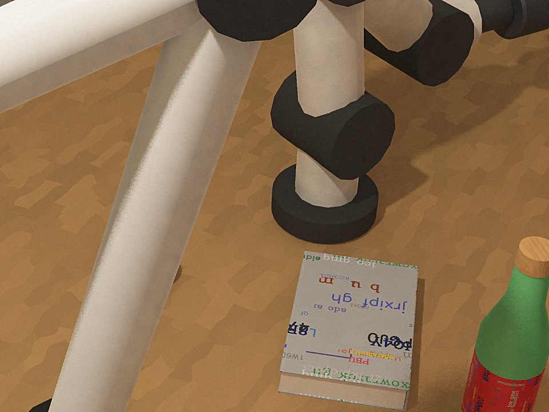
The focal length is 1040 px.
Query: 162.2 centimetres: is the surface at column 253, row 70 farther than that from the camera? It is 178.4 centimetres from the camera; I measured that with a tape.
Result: Yep
